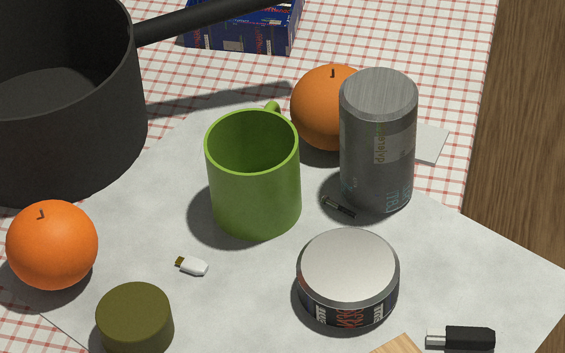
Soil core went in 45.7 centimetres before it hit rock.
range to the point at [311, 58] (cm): 111.5
